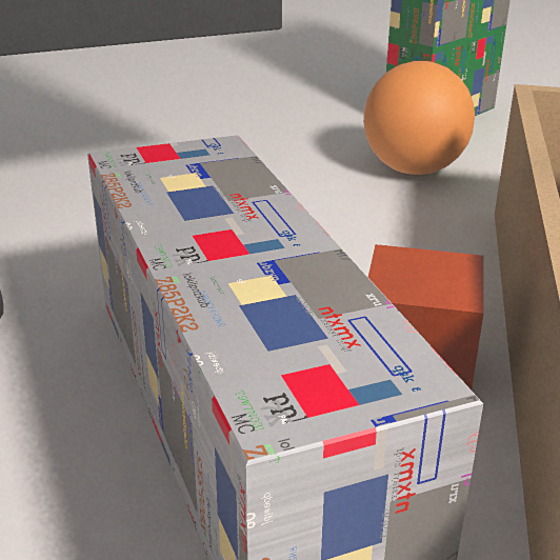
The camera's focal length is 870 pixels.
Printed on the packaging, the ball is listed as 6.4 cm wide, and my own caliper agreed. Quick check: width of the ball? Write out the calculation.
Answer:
Physical size ~ 6.4 cm (as stated)
No estimate is needed, so the answer is 6.4 cm.
